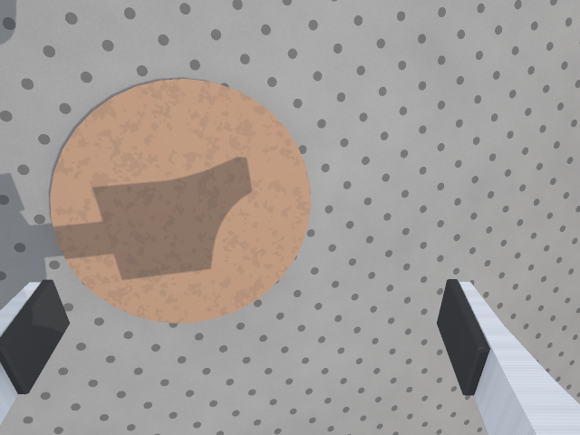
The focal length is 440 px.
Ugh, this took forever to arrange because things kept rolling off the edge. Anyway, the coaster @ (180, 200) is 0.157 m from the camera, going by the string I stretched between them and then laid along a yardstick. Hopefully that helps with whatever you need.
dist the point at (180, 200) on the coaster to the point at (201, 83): 0.041 m.
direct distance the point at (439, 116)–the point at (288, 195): 0.071 m.
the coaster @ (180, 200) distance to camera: 0.157 m.
